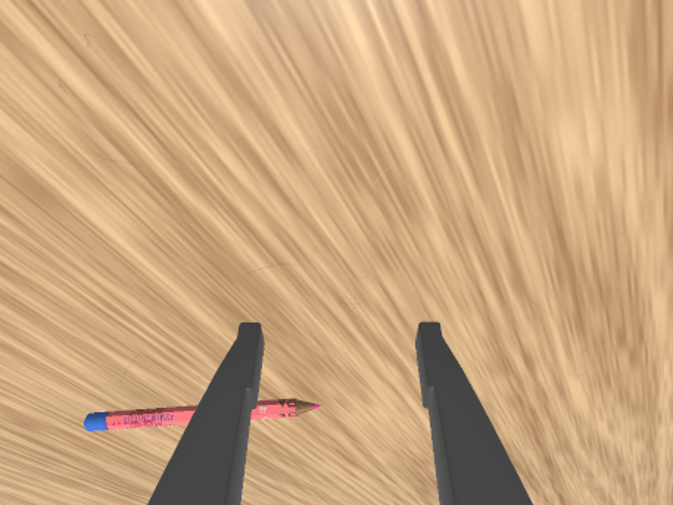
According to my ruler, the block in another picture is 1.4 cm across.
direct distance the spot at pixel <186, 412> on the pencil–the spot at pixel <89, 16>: 17 cm
